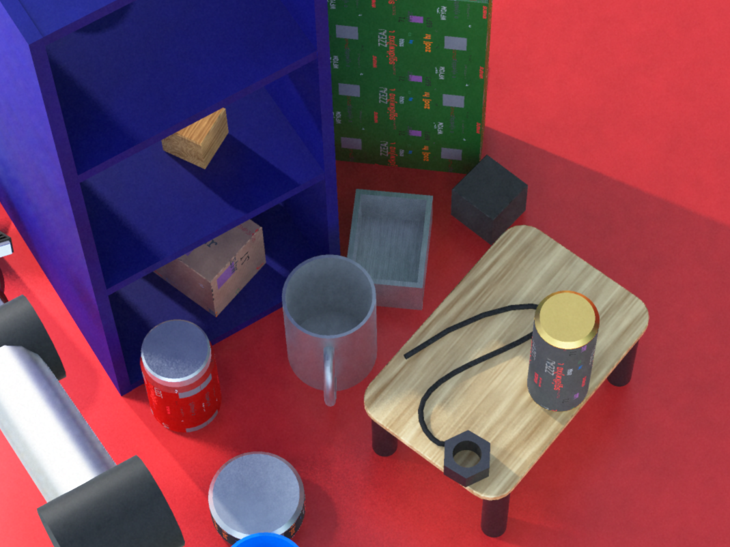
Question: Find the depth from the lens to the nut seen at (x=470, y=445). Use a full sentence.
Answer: The camera is separated from the nut seen at (x=470, y=445) by 1.95 metres.

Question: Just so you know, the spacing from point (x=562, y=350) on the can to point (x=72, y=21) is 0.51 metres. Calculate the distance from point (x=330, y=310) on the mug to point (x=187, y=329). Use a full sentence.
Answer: The distance from point (x=330, y=310) on the mug to point (x=187, y=329) is 0.18 metres.

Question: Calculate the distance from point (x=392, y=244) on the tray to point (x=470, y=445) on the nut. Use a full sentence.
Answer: Going straight from point (x=392, y=244) on the tray to point (x=470, y=445) on the nut covers 0.29 metres.

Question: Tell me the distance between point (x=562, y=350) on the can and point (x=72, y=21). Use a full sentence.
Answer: Measured point to point, point (x=562, y=350) on the can and point (x=72, y=21) are 0.51 metres apart.

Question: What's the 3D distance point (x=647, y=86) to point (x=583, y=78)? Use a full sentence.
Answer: The direct distance between point (x=647, y=86) and point (x=583, y=78) works out to 0.06 metres.

